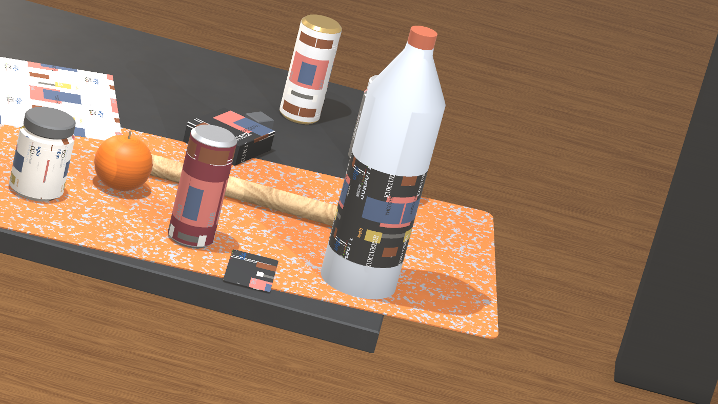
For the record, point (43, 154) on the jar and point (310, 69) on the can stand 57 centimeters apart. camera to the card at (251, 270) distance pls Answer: 343 centimeters
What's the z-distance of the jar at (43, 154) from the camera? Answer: 343 centimeters
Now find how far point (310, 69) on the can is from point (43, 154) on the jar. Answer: 57 centimeters
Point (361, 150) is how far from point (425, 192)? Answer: 305 centimeters
